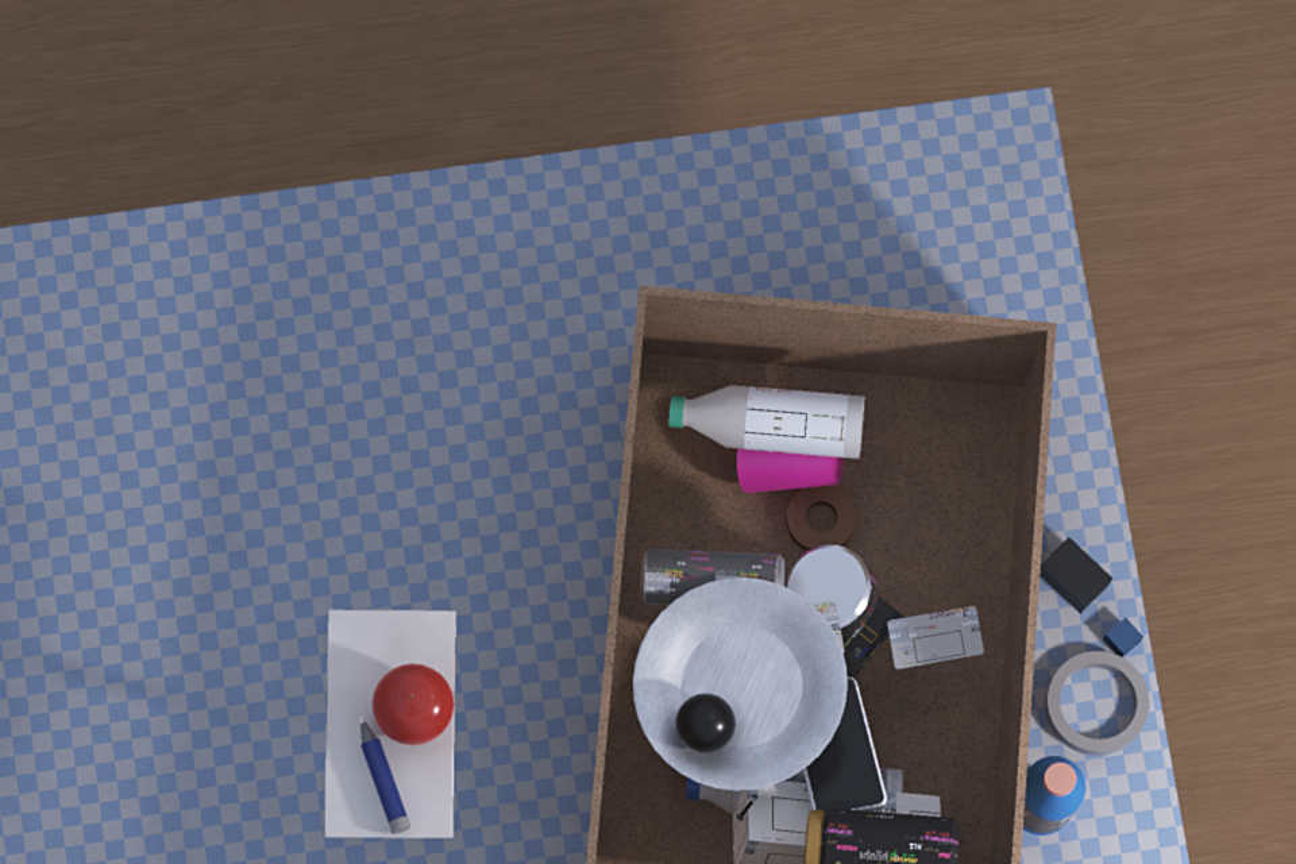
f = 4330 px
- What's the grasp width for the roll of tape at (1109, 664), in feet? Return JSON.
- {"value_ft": 0.3}
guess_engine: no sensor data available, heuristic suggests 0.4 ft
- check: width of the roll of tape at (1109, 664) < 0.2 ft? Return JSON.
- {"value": false}
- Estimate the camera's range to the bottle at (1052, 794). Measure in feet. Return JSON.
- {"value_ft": 13.4}
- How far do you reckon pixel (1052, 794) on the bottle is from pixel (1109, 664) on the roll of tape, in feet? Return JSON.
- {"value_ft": 0.7}
